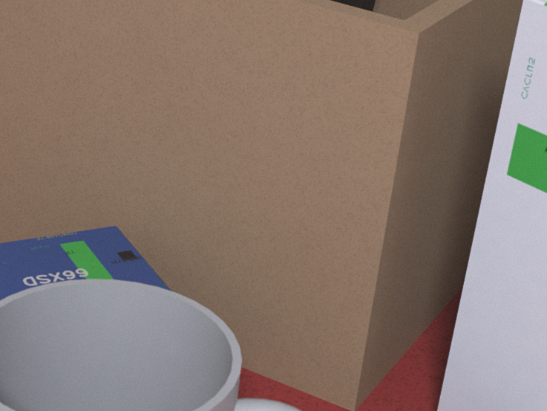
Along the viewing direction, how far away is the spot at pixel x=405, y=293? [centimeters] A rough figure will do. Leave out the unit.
54
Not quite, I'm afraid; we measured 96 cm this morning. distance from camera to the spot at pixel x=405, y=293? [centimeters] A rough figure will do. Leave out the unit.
96
